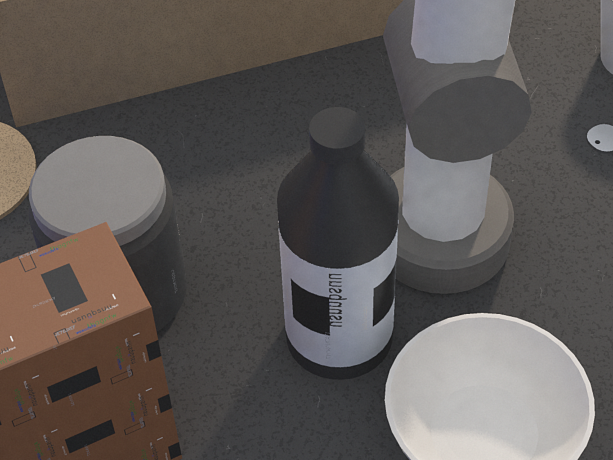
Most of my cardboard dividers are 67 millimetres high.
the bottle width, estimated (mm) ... 67
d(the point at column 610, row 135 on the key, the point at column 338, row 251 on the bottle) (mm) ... 313
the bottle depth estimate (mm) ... 736
